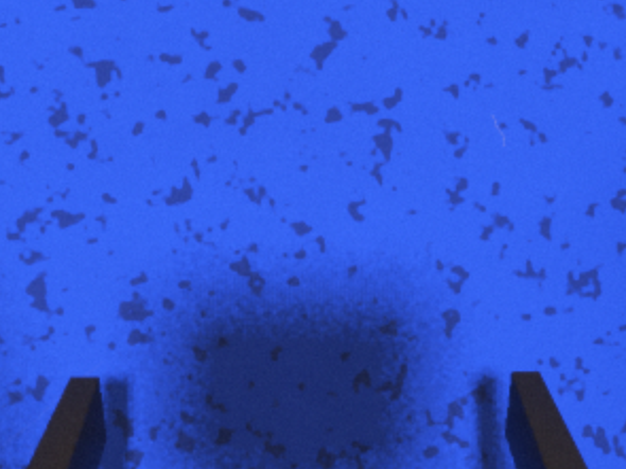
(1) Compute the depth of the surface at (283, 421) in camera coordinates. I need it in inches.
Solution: ~8.4 inches
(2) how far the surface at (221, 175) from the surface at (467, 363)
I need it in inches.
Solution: ~2.7 inches
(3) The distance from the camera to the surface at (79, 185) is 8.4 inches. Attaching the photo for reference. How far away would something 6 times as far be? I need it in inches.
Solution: 50.4 inches
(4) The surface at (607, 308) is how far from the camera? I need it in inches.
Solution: ~8.8 inches
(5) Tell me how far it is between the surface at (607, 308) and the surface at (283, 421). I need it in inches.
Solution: ~3.1 inches
